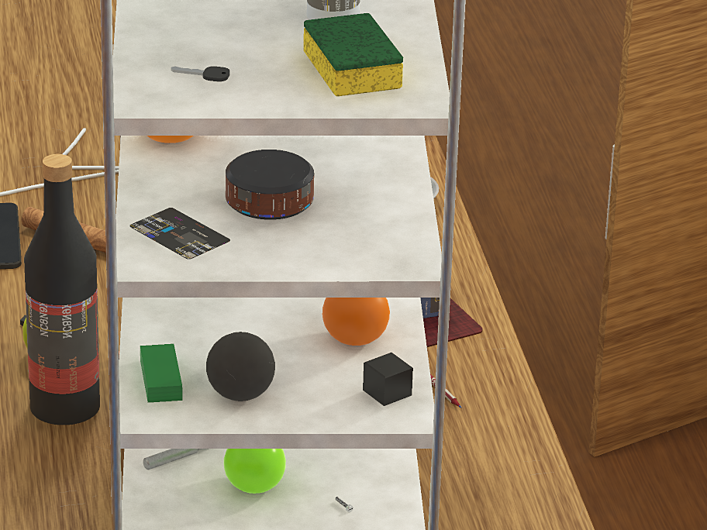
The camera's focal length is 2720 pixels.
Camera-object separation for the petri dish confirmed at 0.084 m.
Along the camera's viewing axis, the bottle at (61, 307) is 2.8 m out.
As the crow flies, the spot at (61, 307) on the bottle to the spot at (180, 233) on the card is 0.3 m.
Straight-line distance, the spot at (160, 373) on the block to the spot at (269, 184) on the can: 0.2 m.
